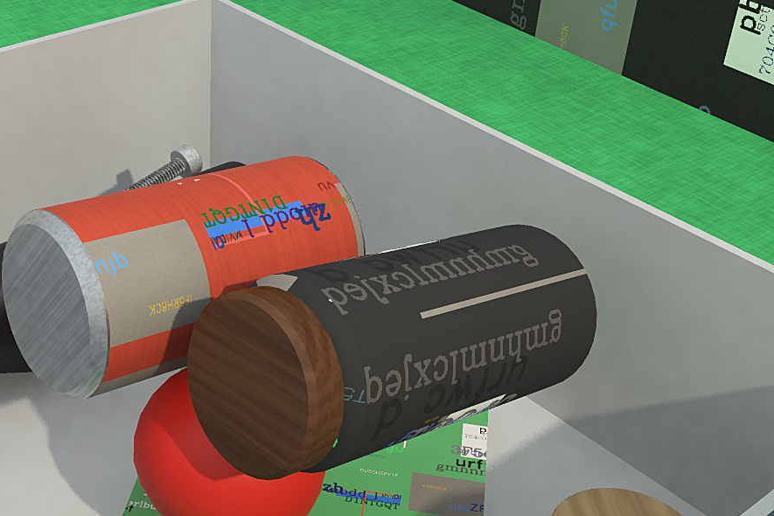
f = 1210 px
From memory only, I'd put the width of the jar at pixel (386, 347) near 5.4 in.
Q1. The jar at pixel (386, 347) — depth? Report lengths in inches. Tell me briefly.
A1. That's 14.4 in.

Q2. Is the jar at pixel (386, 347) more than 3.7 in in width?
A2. no

